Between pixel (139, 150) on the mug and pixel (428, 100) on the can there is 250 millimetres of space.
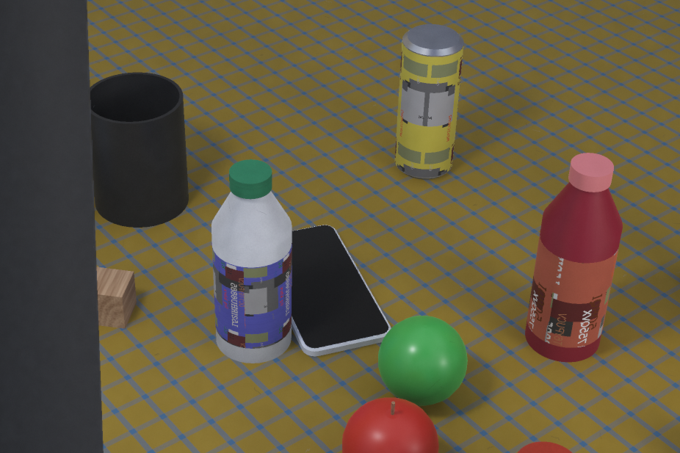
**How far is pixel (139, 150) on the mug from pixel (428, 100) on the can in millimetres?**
250

